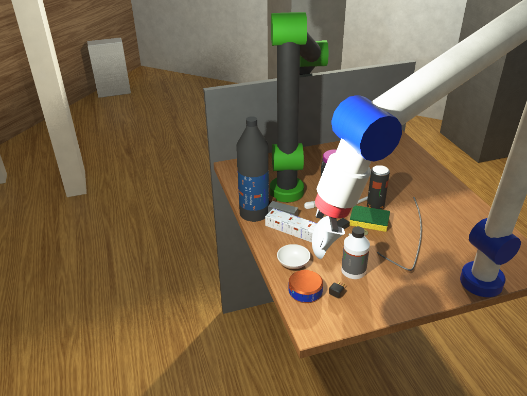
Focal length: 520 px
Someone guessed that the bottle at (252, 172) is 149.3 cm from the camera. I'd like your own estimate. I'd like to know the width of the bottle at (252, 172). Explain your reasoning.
Distance from the camera ≈ 144.3 cm
Opposite edges: (237, 169), (268, 168)
Span in the image = √((268 − 237)² + (169 − 168)²) = 31 px
Real span = distance from the camera × span in the image ÷ focal length = 144.3 × 31 ÷ 520 = 8.6 cm
